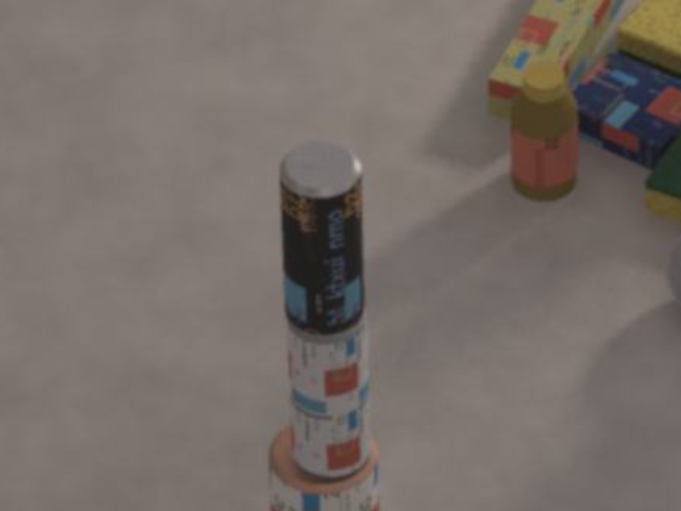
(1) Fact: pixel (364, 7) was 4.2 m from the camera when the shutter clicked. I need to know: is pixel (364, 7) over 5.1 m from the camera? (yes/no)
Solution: No
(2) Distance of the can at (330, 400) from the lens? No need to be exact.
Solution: About 3.8 m
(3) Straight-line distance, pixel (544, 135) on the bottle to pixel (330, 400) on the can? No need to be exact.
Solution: About 0.3 m
